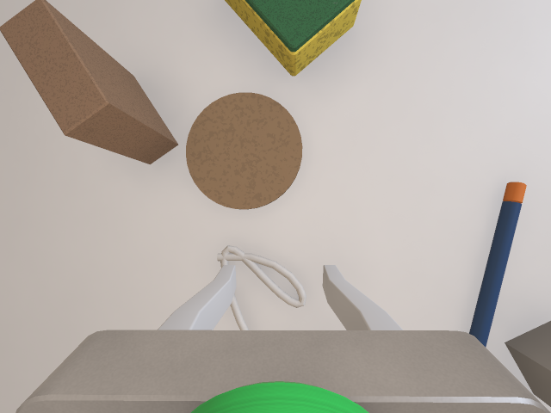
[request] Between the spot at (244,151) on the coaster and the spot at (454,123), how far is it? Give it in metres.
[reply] 0.153 m
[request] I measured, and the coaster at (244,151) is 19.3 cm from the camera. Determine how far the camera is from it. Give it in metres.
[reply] 0.193 m
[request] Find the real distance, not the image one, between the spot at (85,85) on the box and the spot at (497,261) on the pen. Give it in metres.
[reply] 0.263 m
